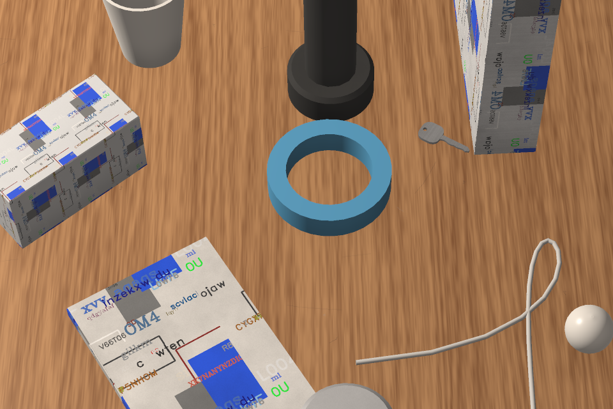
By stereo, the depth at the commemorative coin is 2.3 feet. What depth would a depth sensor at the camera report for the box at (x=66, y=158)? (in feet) Around 4.4 feet
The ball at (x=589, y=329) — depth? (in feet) Around 4.2 feet
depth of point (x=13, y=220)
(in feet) Around 4.4 feet
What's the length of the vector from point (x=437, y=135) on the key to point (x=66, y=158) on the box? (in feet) Around 1.1 feet
